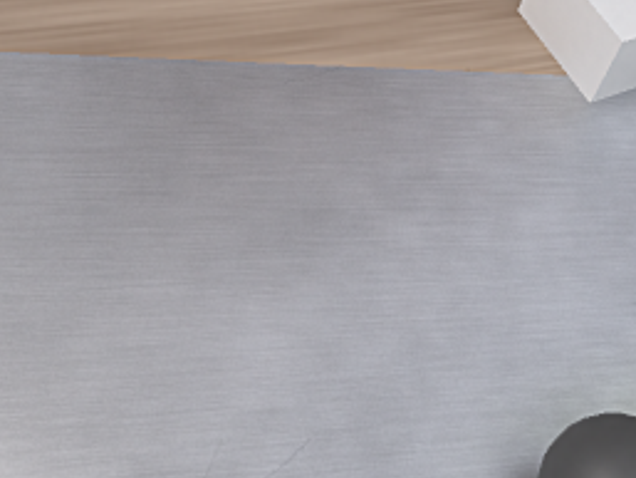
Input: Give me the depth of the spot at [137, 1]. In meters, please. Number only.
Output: 0.29
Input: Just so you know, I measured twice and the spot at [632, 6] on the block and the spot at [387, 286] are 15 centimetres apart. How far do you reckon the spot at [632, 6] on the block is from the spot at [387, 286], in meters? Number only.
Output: 0.15
